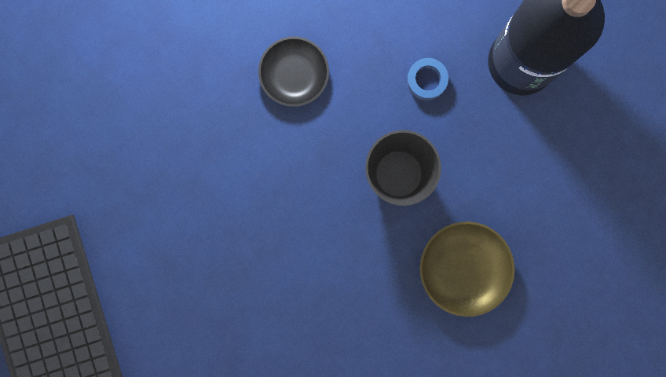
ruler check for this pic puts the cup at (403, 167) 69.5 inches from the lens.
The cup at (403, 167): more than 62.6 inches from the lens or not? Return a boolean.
true

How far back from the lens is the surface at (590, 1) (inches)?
~53.6 inches

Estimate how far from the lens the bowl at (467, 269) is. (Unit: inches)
~69 inches

